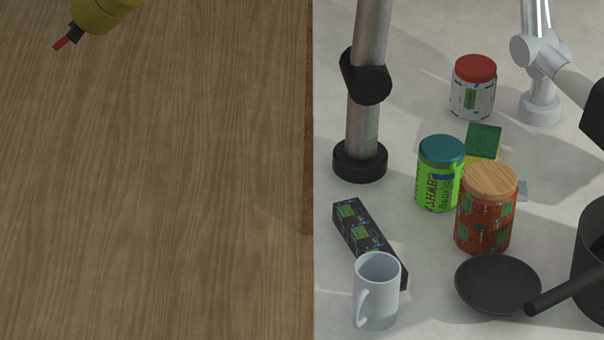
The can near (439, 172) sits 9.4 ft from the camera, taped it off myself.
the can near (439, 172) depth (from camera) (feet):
9.4
